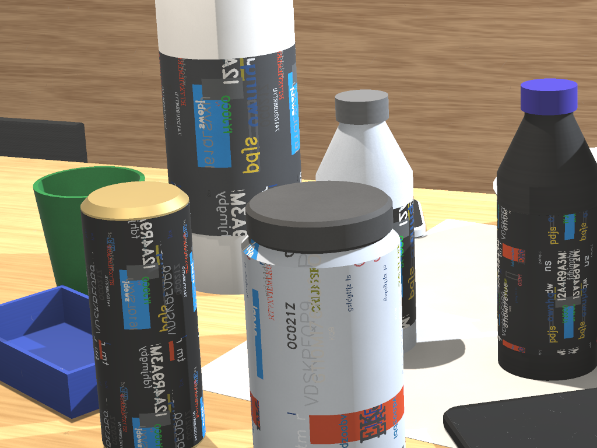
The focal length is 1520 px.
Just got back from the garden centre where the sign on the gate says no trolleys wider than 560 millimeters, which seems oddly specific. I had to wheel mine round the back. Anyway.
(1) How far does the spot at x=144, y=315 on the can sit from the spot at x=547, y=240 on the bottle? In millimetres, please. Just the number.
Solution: 223
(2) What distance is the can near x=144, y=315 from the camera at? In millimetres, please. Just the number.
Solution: 732
